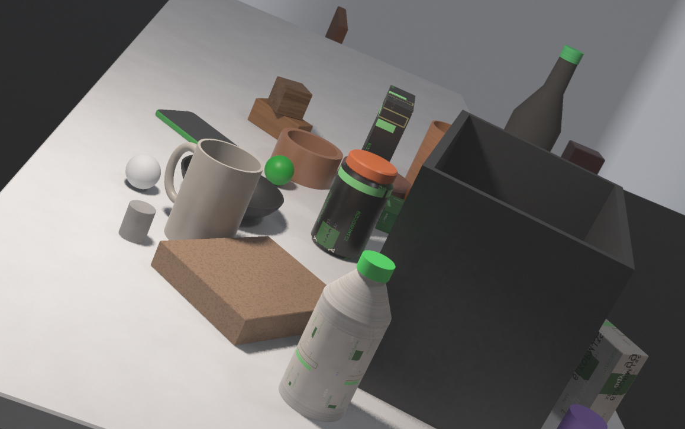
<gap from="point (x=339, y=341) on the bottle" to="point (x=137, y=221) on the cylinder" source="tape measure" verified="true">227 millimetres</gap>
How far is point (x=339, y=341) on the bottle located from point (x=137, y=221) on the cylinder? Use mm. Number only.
227
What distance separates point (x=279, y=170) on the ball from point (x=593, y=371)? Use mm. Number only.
389
